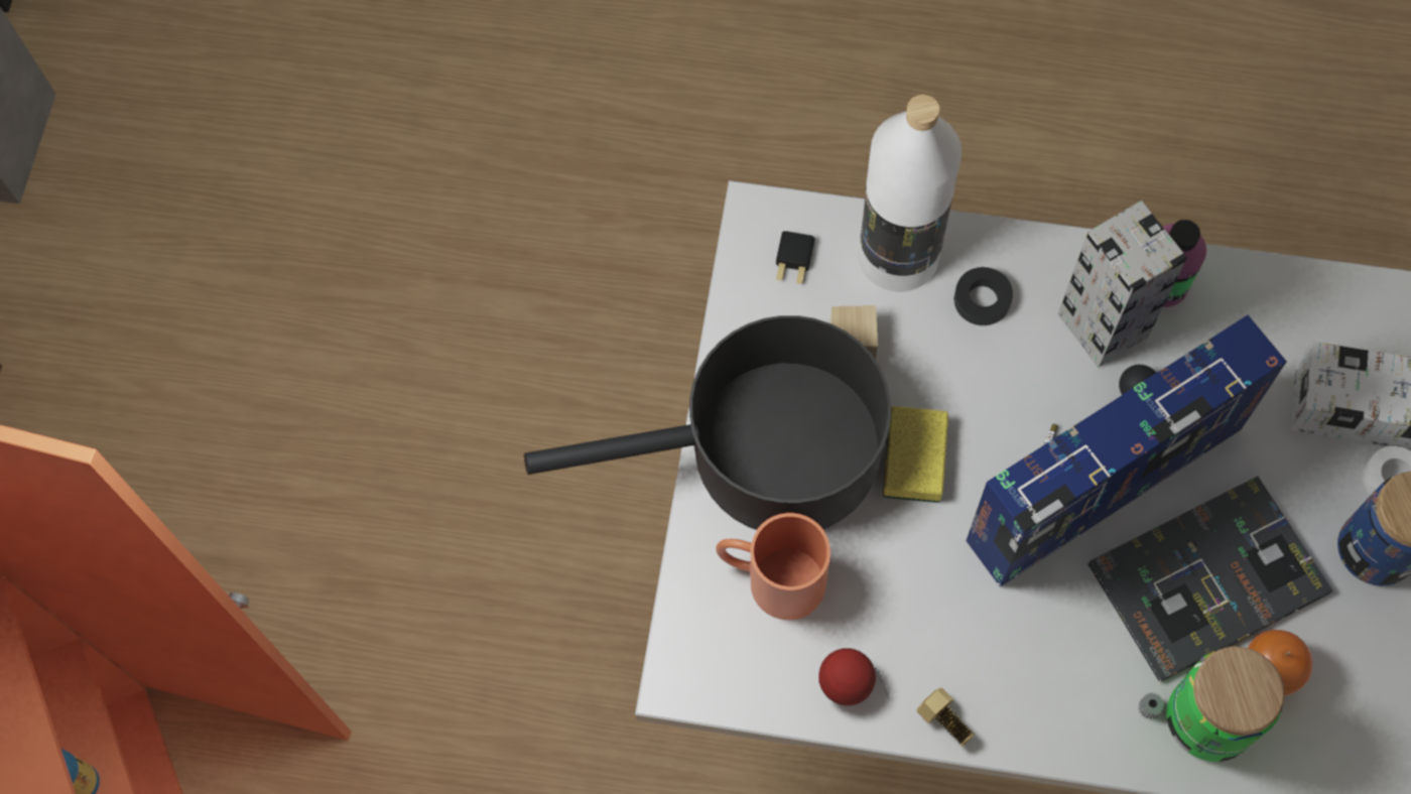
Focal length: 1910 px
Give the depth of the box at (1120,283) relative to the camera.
about 186cm
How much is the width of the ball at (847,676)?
about 5cm
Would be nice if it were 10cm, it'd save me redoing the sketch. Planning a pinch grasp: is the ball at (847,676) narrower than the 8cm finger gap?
yes
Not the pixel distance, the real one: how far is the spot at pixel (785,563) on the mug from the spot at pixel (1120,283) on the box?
about 44cm
